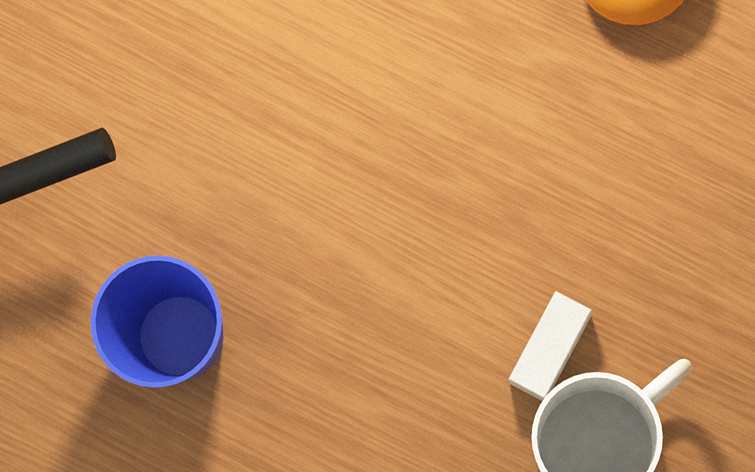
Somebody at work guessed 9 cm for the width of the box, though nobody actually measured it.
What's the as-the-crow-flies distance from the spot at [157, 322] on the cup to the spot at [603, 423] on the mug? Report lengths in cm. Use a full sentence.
The vector from the spot at [157, 322] on the cup to the spot at [603, 423] on the mug has a length of 29 cm.

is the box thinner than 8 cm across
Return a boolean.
True

